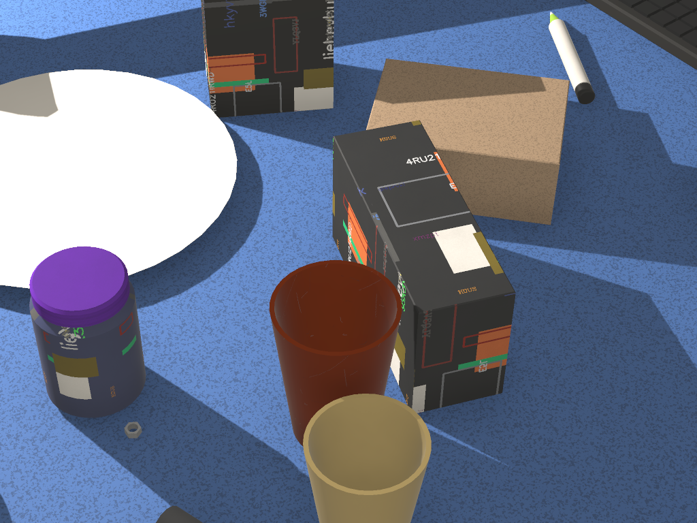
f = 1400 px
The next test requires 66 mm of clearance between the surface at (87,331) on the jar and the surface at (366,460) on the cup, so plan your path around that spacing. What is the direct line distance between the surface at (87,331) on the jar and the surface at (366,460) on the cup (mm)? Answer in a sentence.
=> Taking depth into account, the surface at (87,331) on the jar and the surface at (366,460) on the cup are 189 mm apart.
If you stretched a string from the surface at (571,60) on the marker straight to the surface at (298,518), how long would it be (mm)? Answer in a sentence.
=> The Euclidean distance from the surface at (571,60) on the marker to the surface at (298,518) measures 512 mm.
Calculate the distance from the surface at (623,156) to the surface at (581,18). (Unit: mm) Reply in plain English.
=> Straight-line distance, the surface at (623,156) to the surface at (581,18): 195 mm.
